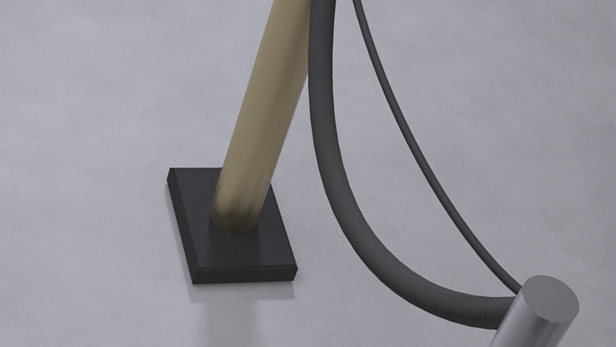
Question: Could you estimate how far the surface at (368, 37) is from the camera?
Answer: 61.5 centimeters

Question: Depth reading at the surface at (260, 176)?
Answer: 76.4 centimeters

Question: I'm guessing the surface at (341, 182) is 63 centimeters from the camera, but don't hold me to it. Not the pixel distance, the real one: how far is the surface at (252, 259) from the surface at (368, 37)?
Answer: 21.2 centimeters

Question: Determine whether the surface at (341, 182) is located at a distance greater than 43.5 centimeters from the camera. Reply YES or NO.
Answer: YES

